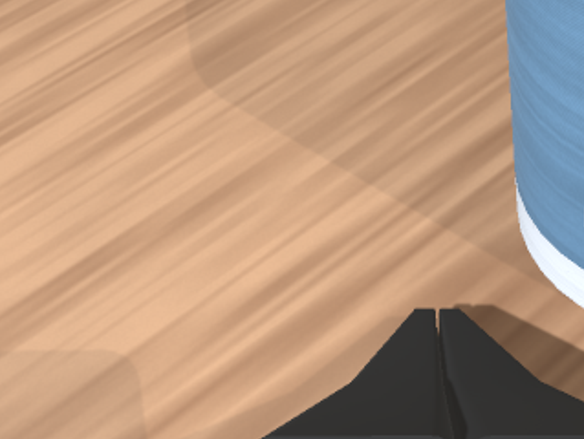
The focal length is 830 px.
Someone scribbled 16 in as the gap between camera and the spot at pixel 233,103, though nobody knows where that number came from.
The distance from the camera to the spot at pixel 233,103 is 9.1 in.
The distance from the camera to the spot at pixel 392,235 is 7.6 in.
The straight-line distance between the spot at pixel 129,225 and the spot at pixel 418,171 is 2.9 in.
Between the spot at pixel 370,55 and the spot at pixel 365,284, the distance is 2.9 in.
